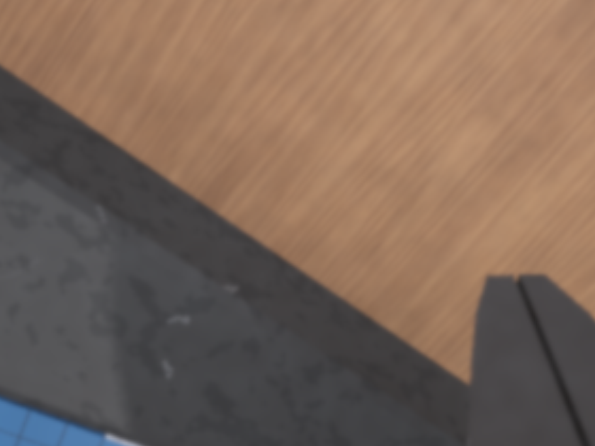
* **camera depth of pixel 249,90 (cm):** 78
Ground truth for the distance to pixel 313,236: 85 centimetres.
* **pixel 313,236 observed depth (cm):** 85
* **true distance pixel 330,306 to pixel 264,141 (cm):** 65
